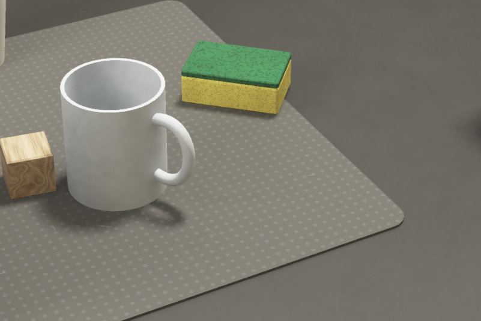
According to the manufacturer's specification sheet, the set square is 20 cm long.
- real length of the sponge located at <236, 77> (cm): 10
